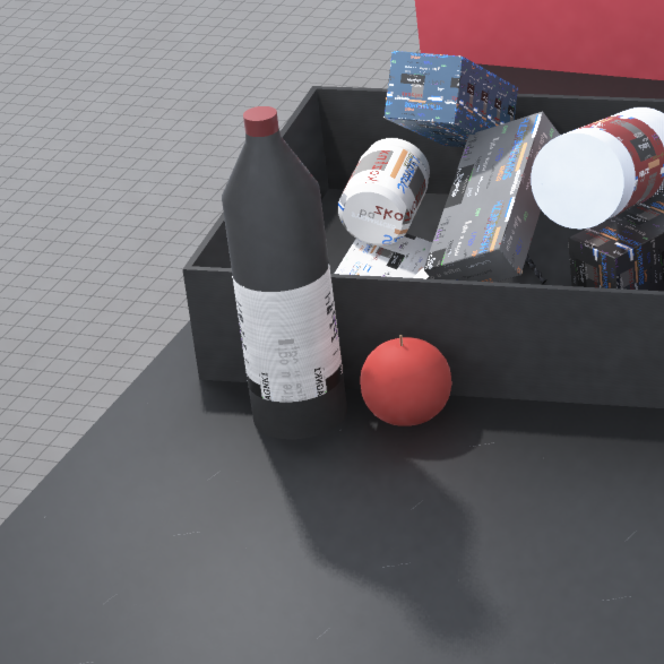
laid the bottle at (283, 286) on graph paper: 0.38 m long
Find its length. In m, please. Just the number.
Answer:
0.38
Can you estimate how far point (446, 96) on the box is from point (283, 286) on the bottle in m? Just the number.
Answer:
0.35
